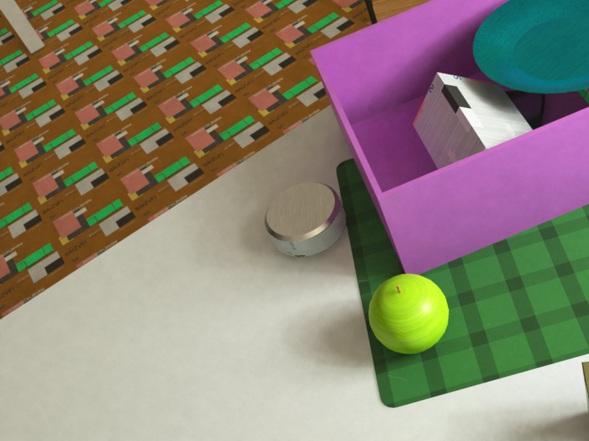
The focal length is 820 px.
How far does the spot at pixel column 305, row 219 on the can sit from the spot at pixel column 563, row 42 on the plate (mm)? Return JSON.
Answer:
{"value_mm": 329}
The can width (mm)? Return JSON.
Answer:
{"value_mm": 82}
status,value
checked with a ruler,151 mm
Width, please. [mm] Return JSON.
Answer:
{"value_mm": 151}
